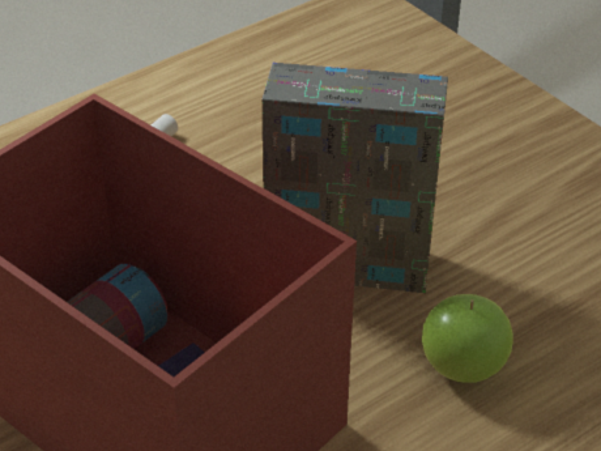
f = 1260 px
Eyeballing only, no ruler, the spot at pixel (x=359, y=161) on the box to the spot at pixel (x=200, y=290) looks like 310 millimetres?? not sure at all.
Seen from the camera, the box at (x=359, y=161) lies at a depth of 1147 millimetres.
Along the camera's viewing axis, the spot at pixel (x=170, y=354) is 1175 millimetres out.
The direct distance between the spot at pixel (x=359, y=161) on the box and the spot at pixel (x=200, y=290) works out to 189 millimetres.
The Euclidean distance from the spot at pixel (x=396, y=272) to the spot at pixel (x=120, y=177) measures 286 millimetres.
